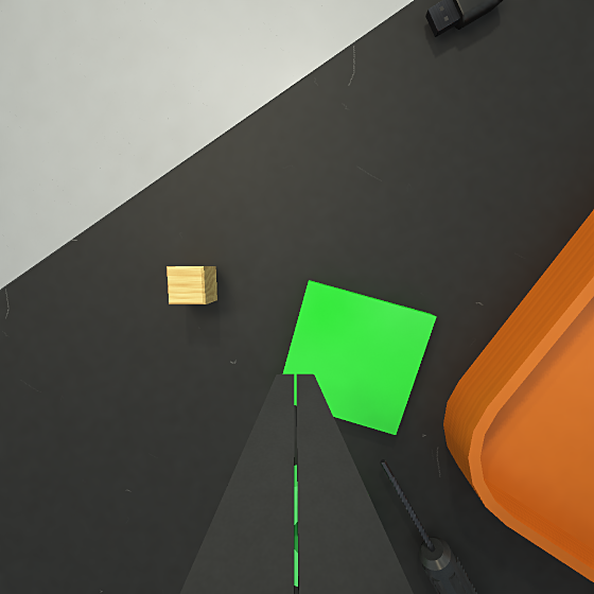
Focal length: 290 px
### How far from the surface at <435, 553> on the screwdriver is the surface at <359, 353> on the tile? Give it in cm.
roughly 12.9 cm

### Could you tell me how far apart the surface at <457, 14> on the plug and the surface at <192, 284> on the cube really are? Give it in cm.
roughly 19.3 cm

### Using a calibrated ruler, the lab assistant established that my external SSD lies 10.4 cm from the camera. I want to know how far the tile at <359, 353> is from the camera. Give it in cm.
roughly 16.9 cm

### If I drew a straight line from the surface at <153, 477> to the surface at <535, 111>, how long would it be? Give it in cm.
roughly 31.7 cm

